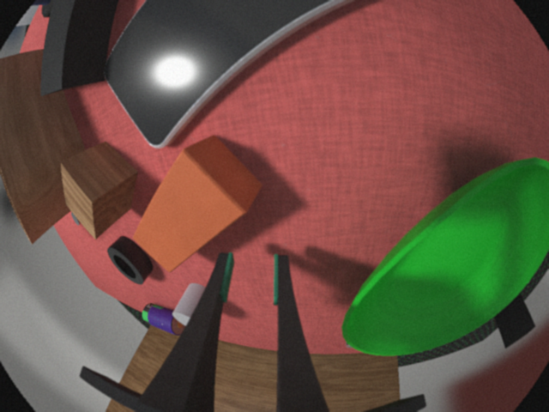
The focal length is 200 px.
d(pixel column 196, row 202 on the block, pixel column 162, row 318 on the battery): 21.5 centimeters
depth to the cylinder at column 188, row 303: 14 centimeters
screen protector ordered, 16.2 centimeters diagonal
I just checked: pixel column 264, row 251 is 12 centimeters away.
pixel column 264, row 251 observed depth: 12 centimeters
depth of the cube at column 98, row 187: 8.1 centimeters
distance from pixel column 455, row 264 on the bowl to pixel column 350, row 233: 9.3 centimeters
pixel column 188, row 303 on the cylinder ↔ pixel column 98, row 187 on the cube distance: 11.5 centimeters
